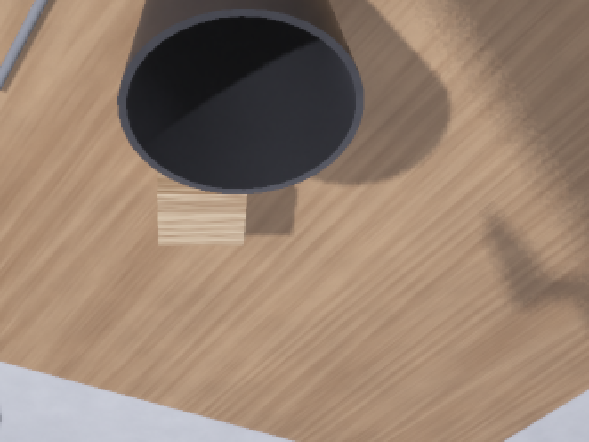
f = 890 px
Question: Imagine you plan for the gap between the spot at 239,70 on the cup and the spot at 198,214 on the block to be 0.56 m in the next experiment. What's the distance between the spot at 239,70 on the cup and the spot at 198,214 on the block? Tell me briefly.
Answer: Approximately 0.084 m.

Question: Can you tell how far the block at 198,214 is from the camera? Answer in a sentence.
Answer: The block at 198,214 sits about 0.432 m away.

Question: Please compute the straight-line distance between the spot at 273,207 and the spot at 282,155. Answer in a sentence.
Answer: I get 0.156 m.

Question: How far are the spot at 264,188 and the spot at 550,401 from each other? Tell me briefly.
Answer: Roughly 0.447 m in a straight line.

